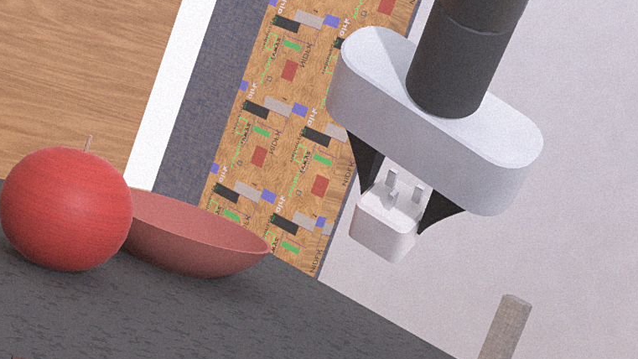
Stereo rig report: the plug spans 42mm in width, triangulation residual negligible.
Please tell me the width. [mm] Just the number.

42

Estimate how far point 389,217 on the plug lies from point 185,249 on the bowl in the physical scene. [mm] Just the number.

117

